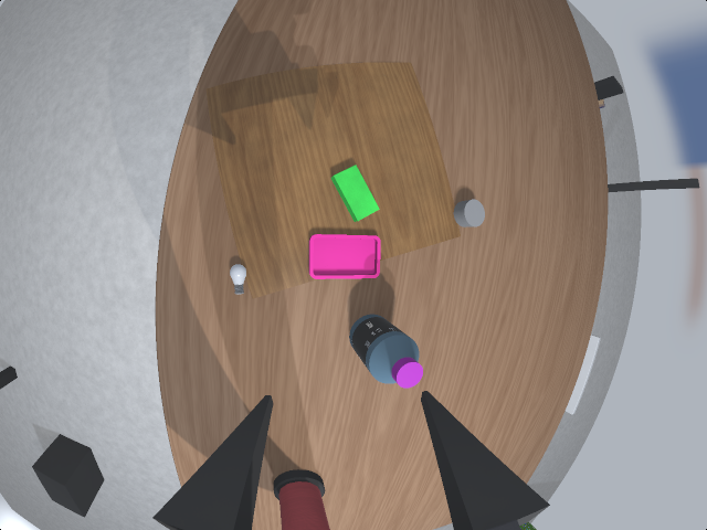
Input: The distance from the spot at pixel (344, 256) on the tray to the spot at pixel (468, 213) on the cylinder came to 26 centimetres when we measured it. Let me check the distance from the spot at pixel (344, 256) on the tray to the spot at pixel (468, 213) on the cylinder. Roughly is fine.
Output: It comes to 26 centimetres.
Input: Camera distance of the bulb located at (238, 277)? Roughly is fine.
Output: 41 centimetres from the camera.
